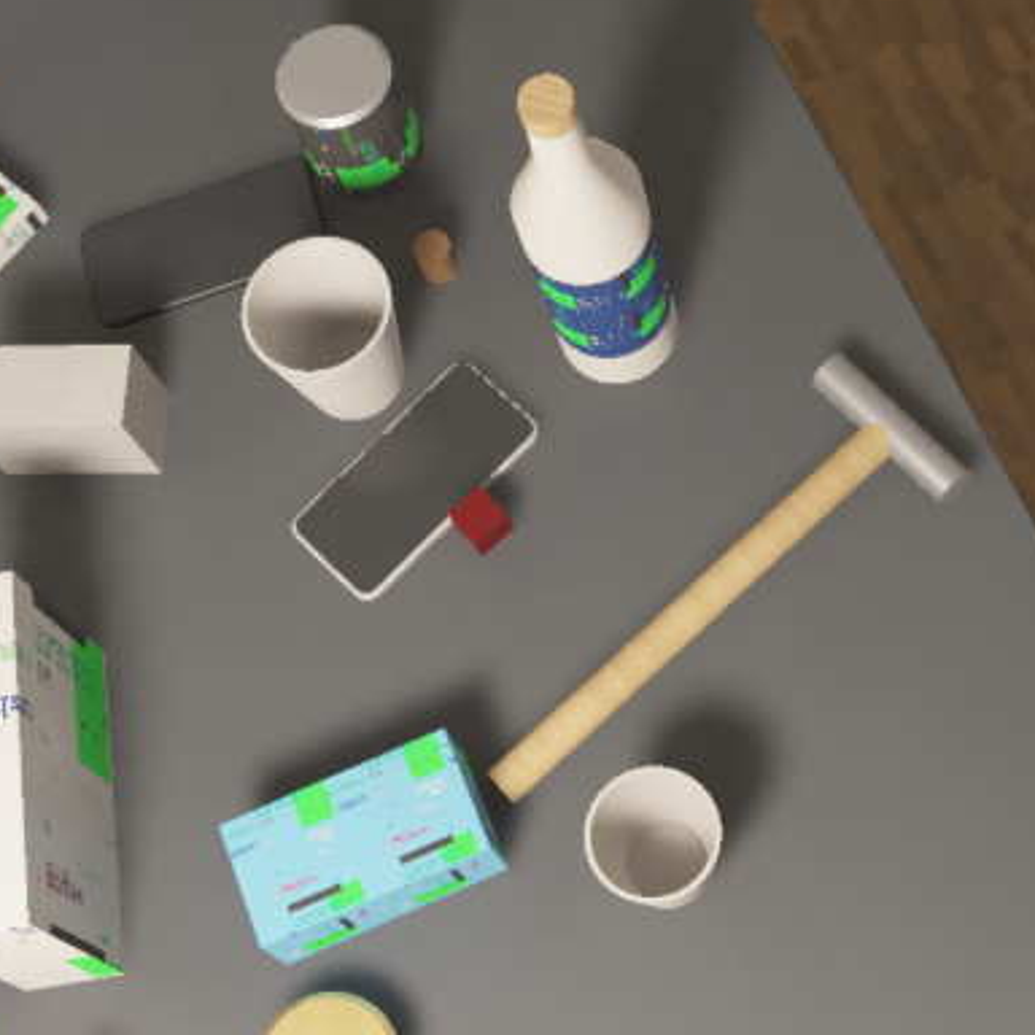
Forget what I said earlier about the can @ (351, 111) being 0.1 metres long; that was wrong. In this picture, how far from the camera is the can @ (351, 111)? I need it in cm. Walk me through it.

Actual span ~ 12.1 cm
Opposite edges: (310, 31), (391, 192)
Apparent span = sqrt((391 - 310)**2 + (192 - 31)**2) = 180 px
Focal length ~ 2490 px
Distance = focal length * actual span / apparent span = 2490 * 12.1 / 180 = 167.4 cm
